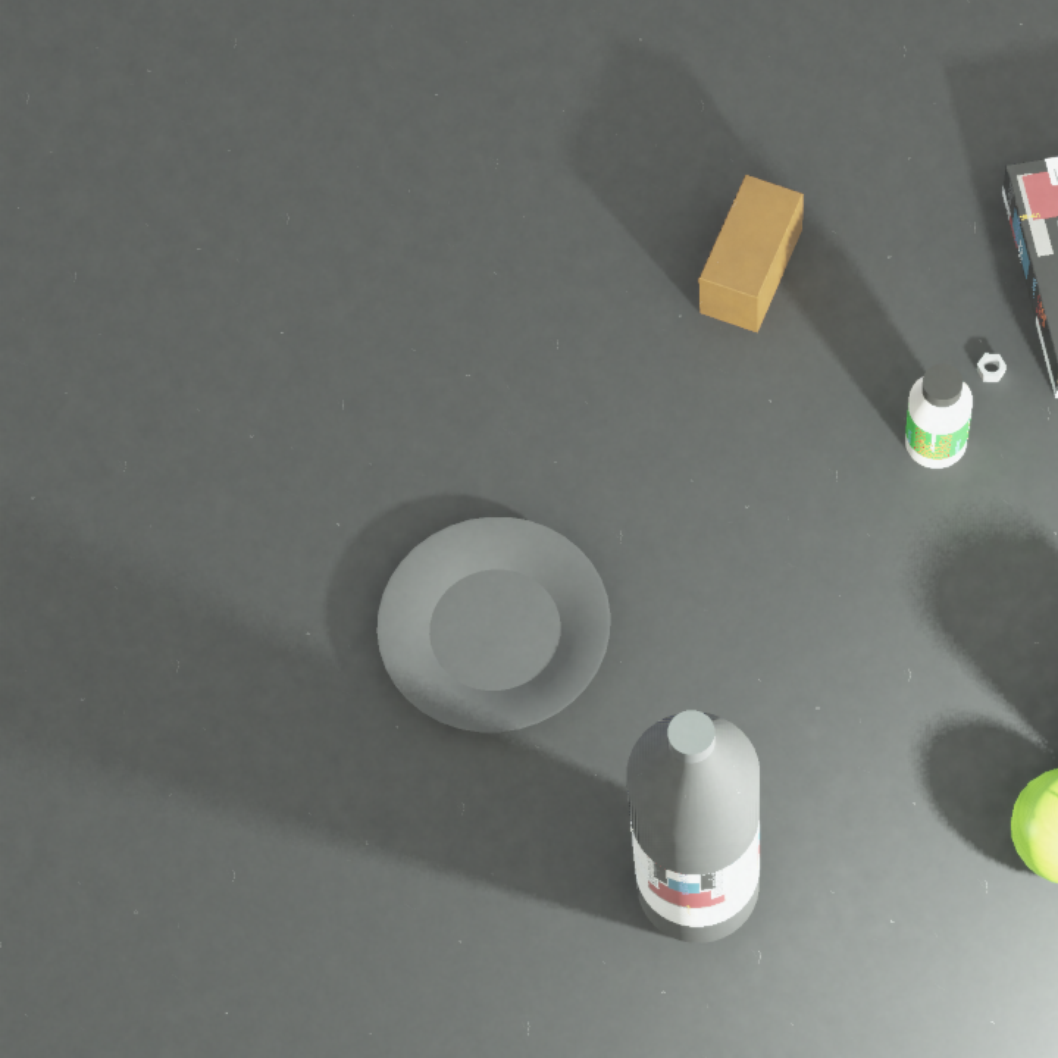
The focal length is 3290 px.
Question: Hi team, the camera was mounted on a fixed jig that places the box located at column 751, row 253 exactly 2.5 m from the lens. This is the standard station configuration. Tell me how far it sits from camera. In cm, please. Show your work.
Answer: Distance from the camera ≈ 250.0 cm (given)
No estimate is needed, so the answer is 250.0 cm.
